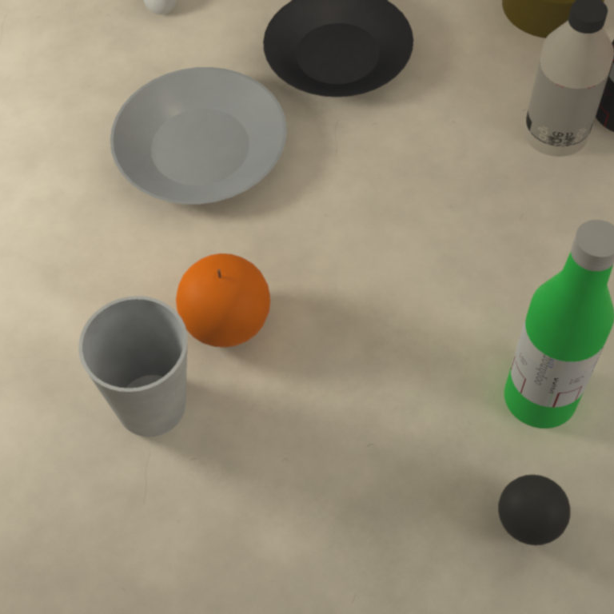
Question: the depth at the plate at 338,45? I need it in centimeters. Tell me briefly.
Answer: 115.1 cm from the camera.

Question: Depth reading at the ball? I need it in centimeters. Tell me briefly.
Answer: 82.7 cm from the camera.

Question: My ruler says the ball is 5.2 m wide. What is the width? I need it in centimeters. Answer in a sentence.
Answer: About 5.2 cm, going by the photo. Is 5.2 m a typo?

